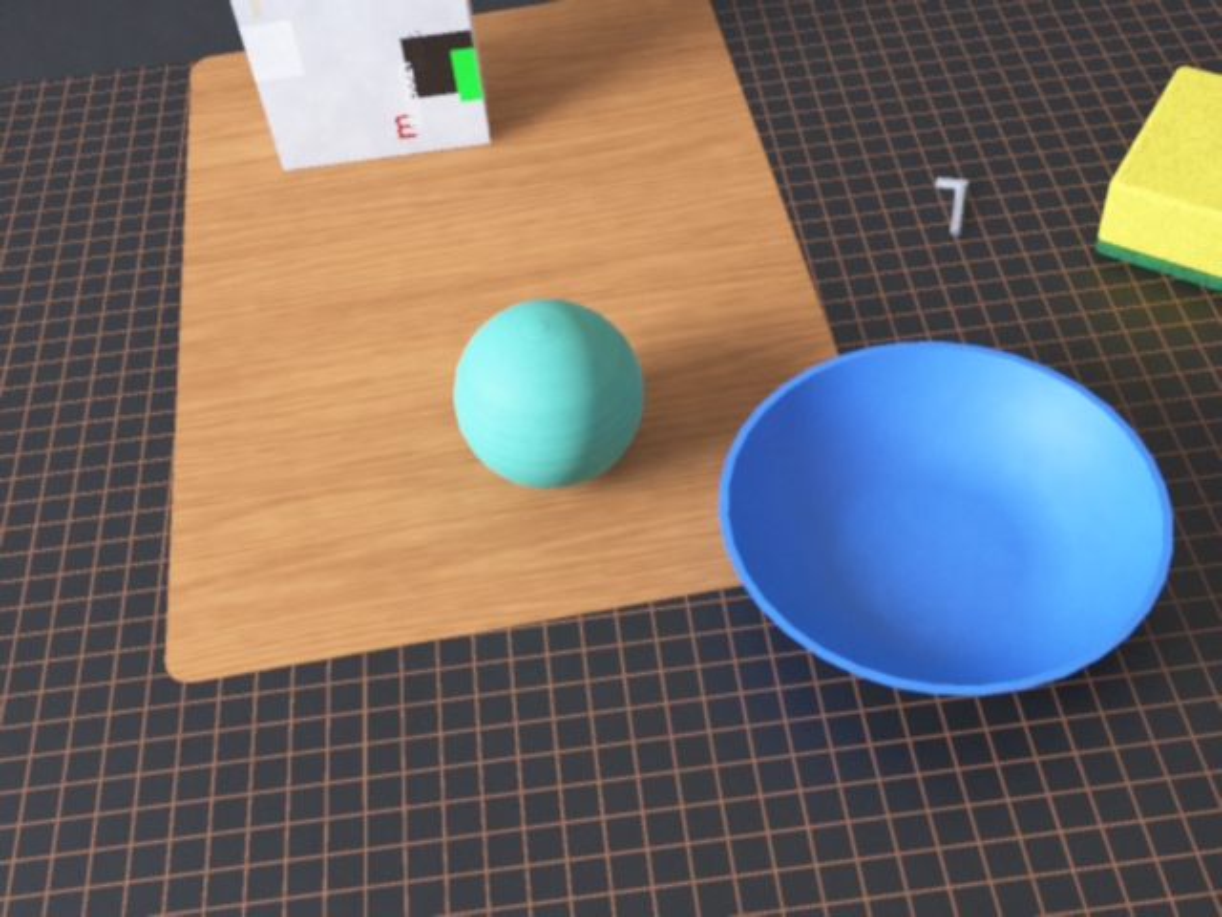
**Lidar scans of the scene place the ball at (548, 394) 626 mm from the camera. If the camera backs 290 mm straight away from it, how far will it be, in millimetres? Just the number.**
916

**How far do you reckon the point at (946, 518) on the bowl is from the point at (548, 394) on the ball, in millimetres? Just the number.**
186

